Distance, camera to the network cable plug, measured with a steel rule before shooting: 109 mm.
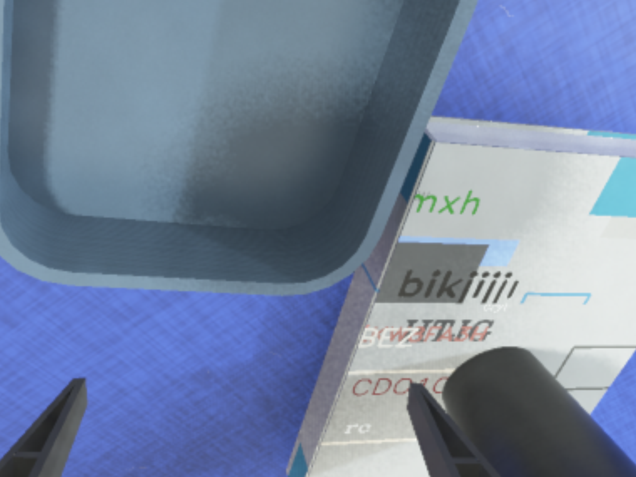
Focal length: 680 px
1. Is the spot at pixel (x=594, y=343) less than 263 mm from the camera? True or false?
False.
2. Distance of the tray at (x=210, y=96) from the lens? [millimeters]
About 217 mm.
